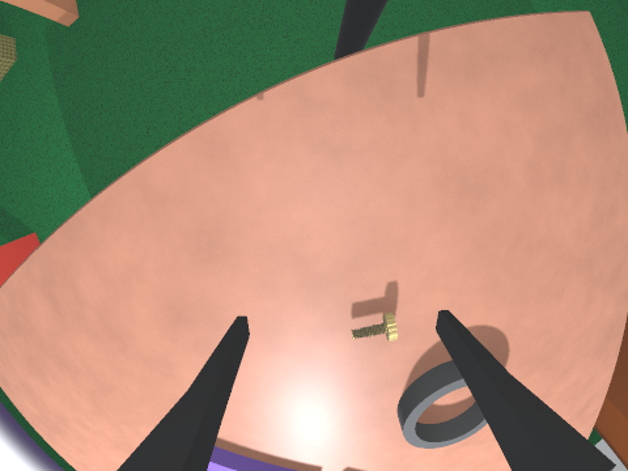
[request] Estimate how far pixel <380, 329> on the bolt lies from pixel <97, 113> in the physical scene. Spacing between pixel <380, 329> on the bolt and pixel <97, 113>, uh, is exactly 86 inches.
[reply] 86 inches
